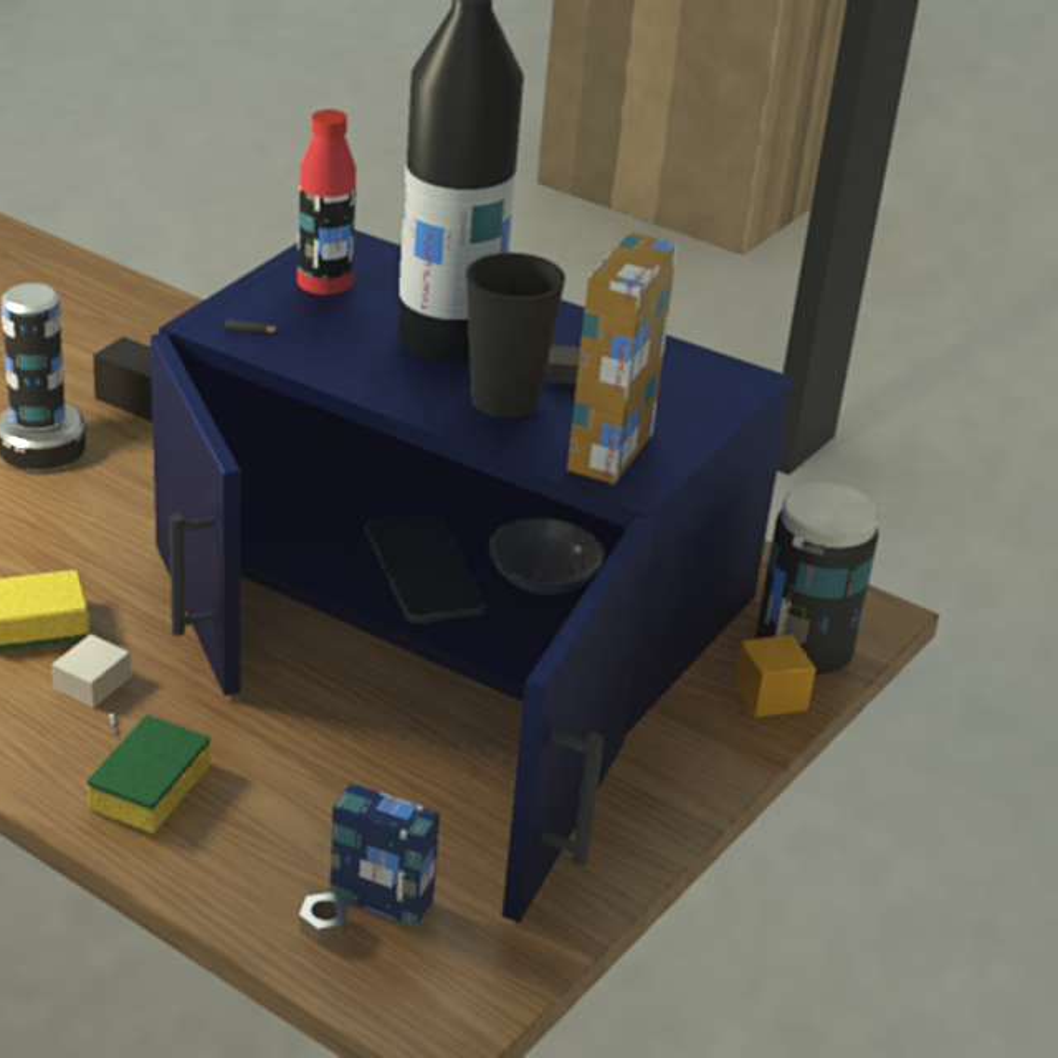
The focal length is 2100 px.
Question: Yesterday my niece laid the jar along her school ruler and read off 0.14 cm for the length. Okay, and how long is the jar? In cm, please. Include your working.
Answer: 0.14 cm can't be right, so I'll go by the picture.
Depth ≈ 171.2 cm
Edge pixels: (801, 647), (836, 485)
Apparent size = sqrt((836 - 801)^2 + (647 - 485)^2) = 166 px
Real size = depth * apparent size / focal length = 171.2 * 166 / 2100 = 13.5 cm
